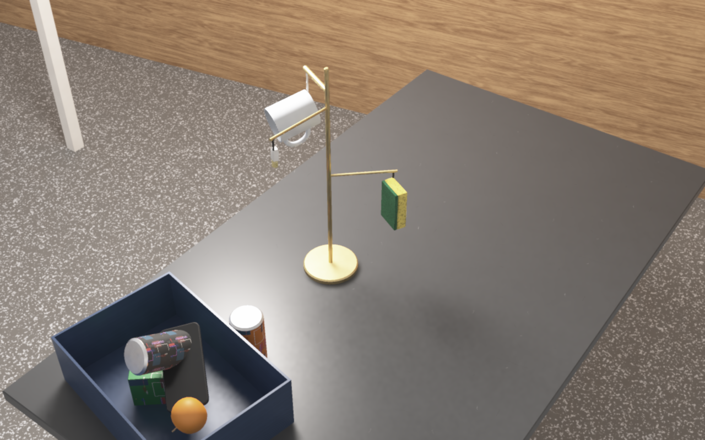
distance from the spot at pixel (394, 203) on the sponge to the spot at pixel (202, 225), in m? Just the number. 1.8
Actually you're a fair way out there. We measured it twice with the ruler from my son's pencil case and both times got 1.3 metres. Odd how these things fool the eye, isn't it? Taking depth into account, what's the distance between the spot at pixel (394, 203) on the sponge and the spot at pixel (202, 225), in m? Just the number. 1.3
